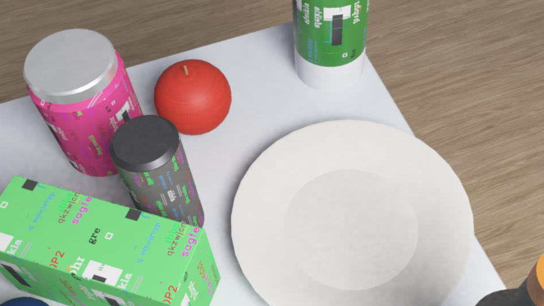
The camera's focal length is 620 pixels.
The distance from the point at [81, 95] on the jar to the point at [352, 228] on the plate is 10 inches.
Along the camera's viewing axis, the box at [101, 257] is 18 inches out.
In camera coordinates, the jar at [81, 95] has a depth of 20 inches.
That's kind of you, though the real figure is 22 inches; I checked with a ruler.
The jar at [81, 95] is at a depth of 22 inches.
